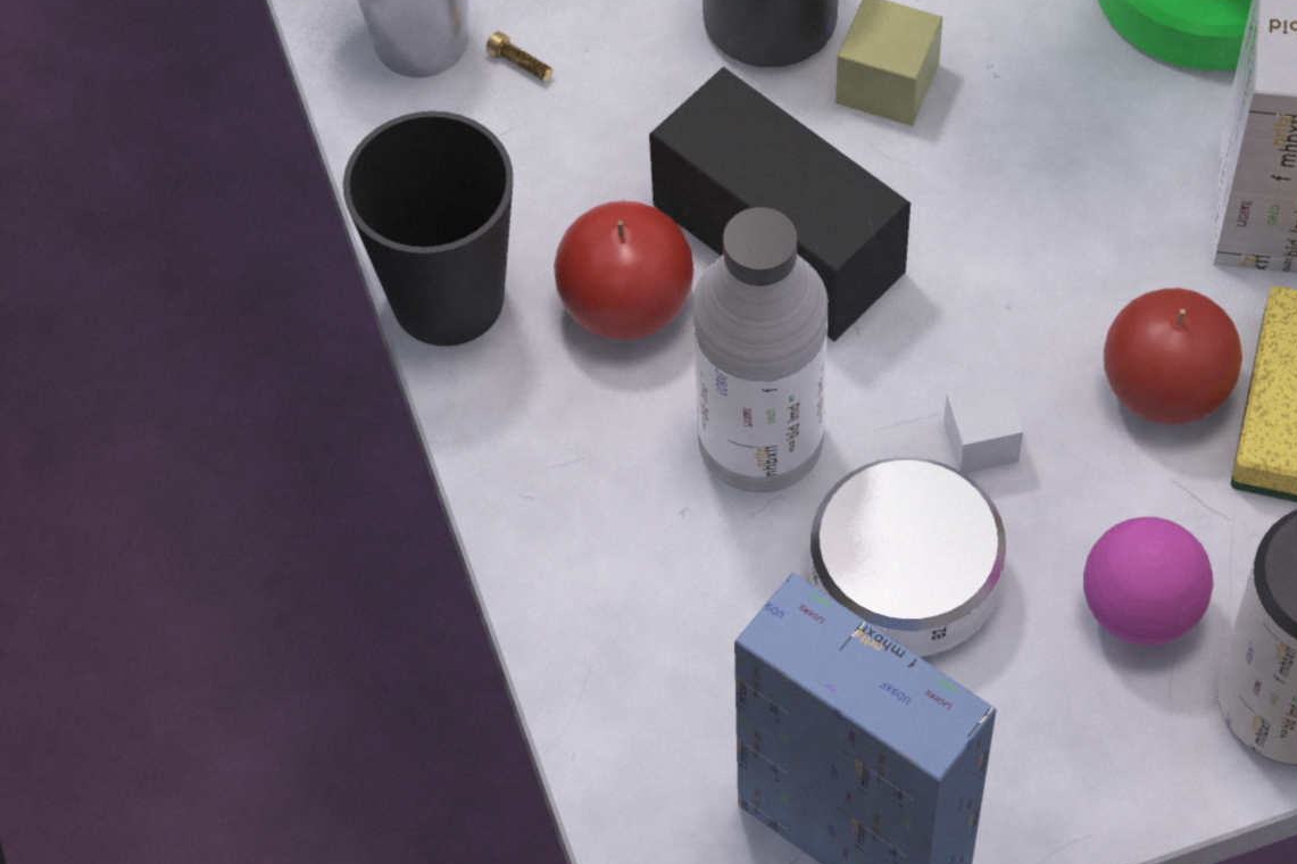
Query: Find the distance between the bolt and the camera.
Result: Somewhere near 150.1 cm.
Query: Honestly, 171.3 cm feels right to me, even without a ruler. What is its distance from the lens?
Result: The depth is 150.1 cm.
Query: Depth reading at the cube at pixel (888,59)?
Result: 146 cm.
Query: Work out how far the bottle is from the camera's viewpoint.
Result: About 128.9 cm.
